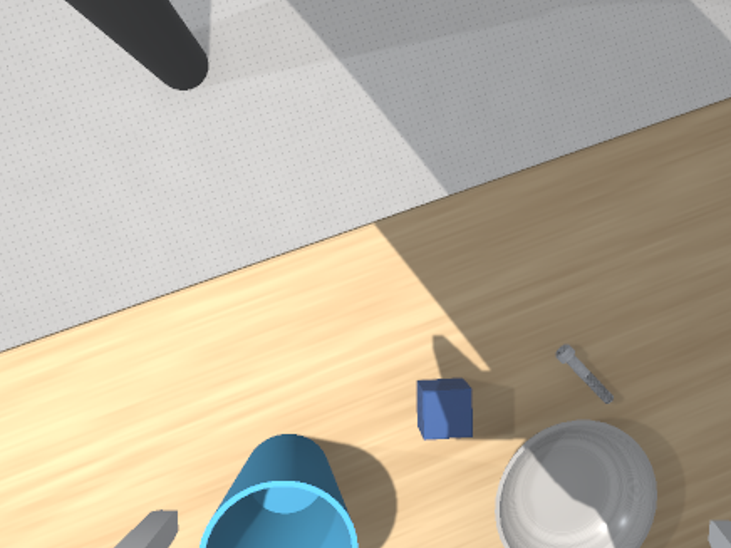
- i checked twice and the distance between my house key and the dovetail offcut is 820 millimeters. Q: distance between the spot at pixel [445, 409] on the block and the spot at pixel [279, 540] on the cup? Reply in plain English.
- As the crow flies, the spot at pixel [445, 409] on the block to the spot at pixel [279, 540] on the cup is 127 millimeters.
